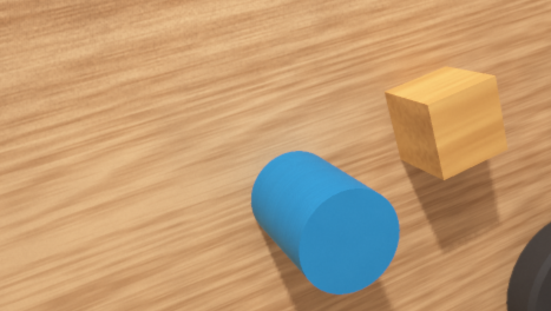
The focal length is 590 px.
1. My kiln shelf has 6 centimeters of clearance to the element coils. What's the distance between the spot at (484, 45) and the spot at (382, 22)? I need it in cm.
~6 centimeters
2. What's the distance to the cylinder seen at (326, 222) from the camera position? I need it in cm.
~22 centimeters
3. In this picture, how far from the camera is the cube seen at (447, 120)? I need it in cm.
~25 centimeters
